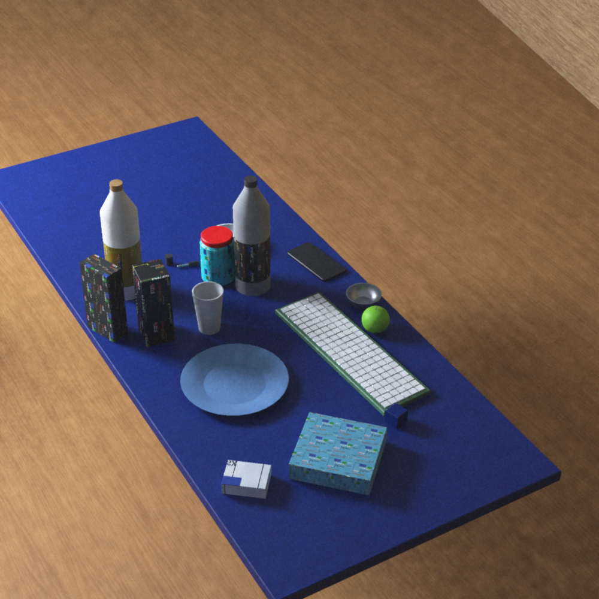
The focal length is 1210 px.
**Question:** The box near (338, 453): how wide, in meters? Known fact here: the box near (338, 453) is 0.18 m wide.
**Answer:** 0.18 m

